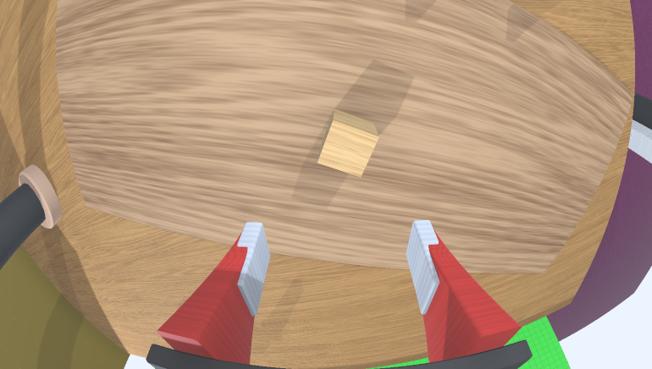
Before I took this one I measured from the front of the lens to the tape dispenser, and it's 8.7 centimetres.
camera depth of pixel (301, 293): 25 centimetres
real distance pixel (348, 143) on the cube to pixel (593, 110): 21 centimetres
